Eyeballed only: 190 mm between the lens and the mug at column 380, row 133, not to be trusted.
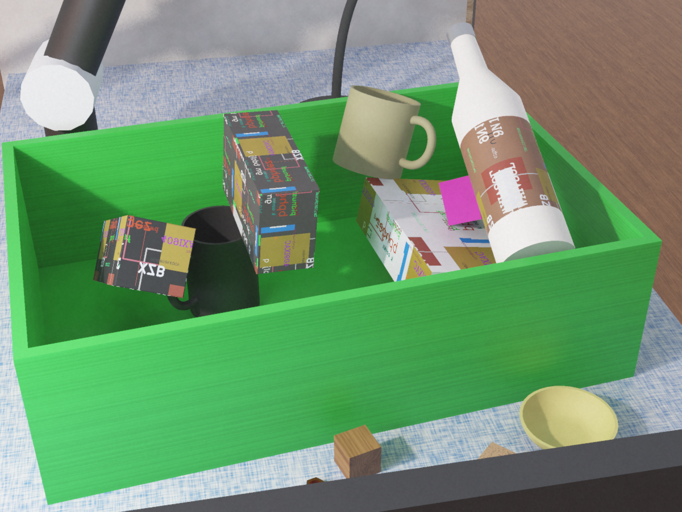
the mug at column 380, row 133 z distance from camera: 1142 mm
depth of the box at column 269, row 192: 973 mm
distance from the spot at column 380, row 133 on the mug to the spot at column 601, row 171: 2055 mm
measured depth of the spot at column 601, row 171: 3052 mm
